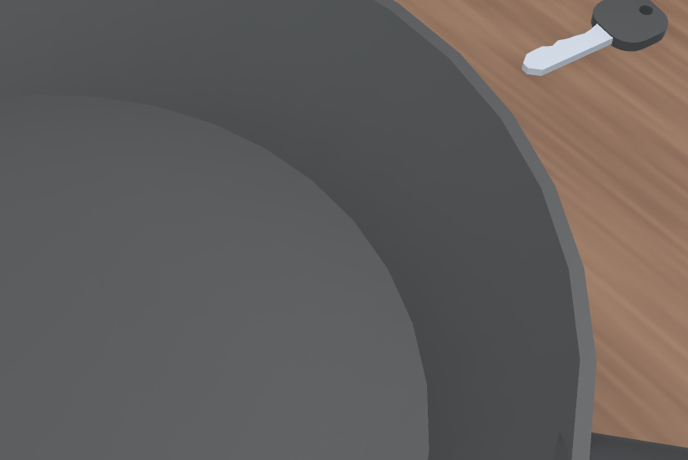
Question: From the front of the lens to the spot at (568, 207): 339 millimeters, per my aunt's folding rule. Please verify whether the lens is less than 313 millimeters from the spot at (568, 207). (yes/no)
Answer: No

